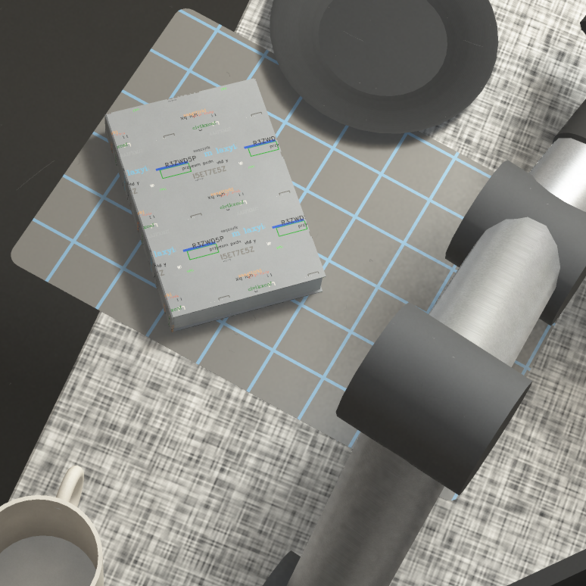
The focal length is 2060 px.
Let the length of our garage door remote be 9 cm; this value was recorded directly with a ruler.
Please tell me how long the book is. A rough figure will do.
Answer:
~18 cm.
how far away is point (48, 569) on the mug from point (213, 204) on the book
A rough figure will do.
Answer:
~30 cm.
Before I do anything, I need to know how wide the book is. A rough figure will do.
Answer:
~12 cm.
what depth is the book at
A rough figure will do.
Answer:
~157 cm.
